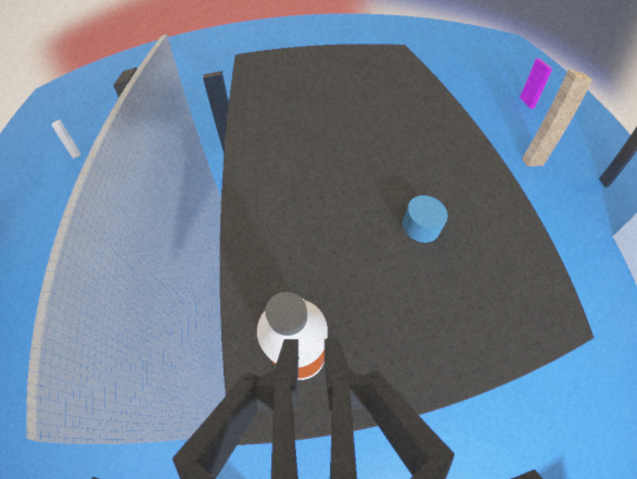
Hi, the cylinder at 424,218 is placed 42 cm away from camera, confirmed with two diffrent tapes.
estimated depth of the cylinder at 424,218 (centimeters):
42
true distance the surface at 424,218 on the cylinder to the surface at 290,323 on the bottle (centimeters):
28.7
